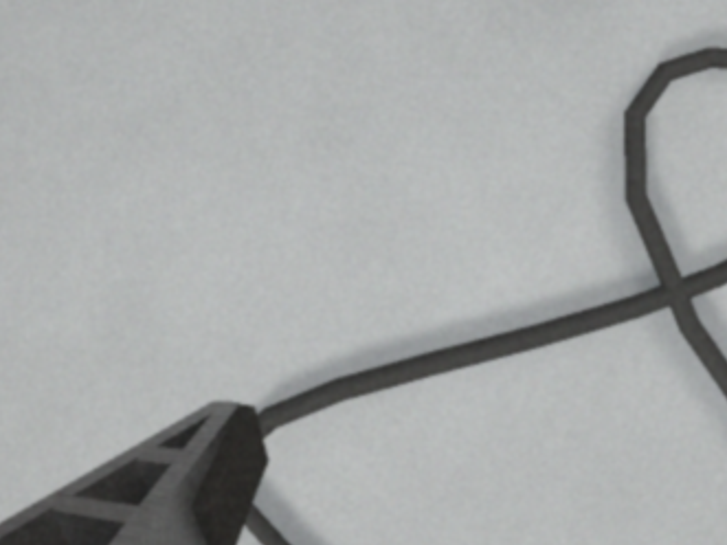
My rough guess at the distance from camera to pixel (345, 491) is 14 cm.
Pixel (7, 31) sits 17 cm from the camera.
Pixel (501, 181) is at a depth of 15 cm.
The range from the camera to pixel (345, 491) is 15 cm.
